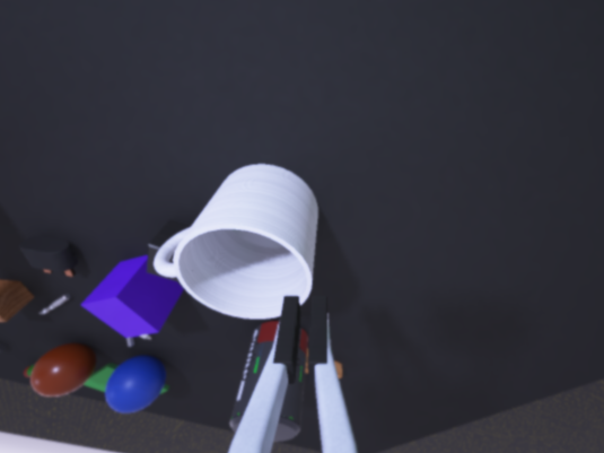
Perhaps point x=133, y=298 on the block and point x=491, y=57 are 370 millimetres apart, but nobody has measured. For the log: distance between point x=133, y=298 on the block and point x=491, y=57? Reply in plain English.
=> Around 347 millimetres, point to point.
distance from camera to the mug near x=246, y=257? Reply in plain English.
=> The camera is 250 millimetres from the mug near x=246, y=257.
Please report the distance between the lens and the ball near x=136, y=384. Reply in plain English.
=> It's 384 millimetres away.
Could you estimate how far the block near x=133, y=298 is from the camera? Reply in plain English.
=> 266 millimetres, roughly.
